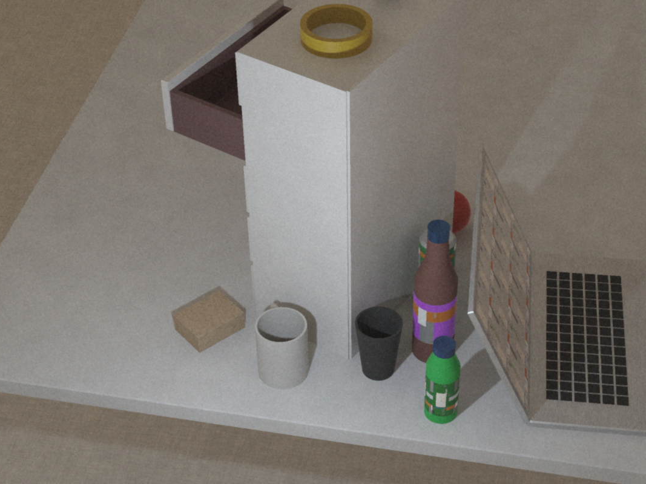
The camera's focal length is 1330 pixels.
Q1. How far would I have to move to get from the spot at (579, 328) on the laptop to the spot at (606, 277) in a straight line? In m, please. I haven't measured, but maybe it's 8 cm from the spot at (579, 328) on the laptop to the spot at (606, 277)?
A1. ~0.12 m

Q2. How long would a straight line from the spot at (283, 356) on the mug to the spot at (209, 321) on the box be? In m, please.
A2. ~0.16 m

